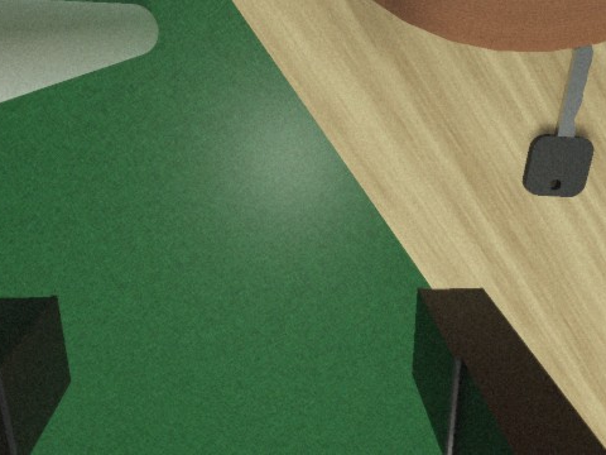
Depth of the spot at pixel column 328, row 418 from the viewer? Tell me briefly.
It's 1.395 m away.
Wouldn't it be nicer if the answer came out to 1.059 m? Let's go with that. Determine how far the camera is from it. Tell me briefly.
Roughly 1.395 m from the viewpoint.
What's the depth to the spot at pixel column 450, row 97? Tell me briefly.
It's 0.202 m away.
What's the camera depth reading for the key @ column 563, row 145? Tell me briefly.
Estimated at 0.206 m.
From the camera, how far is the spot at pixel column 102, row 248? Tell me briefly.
1.22 m from the camera.
